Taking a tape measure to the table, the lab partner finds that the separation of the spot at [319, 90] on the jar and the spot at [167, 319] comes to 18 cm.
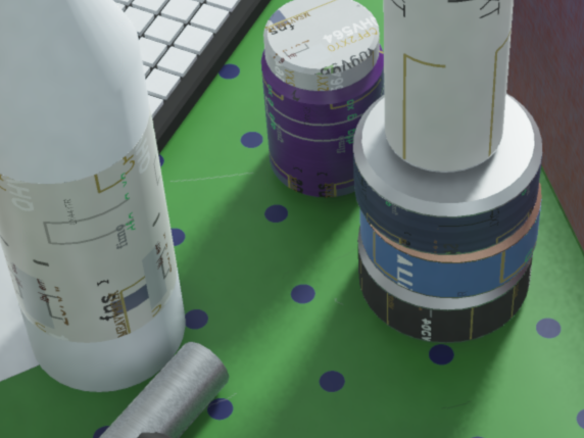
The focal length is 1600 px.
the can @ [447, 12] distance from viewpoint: 86 cm
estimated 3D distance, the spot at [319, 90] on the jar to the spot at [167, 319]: 18 cm
